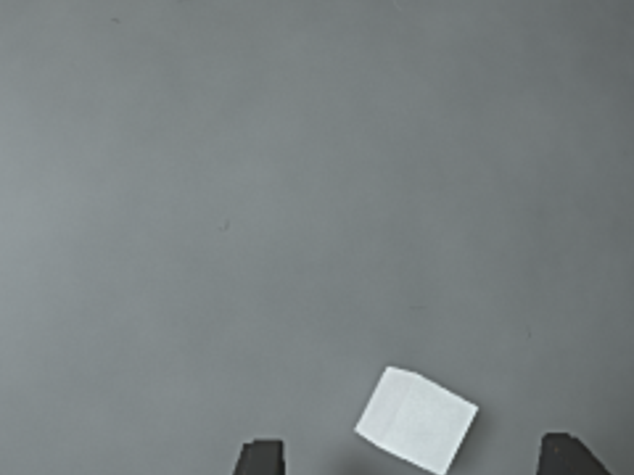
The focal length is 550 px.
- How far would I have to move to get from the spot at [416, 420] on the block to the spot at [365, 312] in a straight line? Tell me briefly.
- About 0.043 m, straight-line.
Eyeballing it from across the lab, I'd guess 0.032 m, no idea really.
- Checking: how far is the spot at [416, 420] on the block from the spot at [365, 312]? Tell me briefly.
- Around 0.043 m, point to point.
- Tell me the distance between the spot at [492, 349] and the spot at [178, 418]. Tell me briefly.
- Close to 0.118 m.
